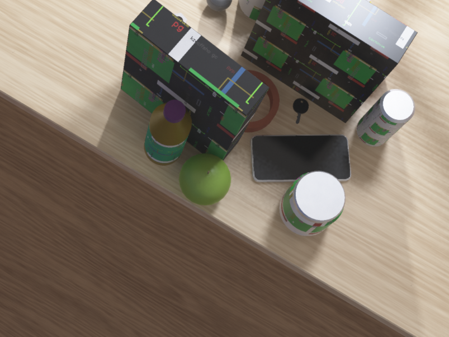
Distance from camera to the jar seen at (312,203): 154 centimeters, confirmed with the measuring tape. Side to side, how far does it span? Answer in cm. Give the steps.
Distance: about 154.0 cm (your figure)
Edges: (292, 183), (332, 223)
Size in pixels = sqrt((332 - 292)^2 + (223 - 183)^2) = 57 px
Focal length: about 990 px
Actual size = distance * size in pixels / focal length = 154.0 * 57 / 990 = 8.9 cm
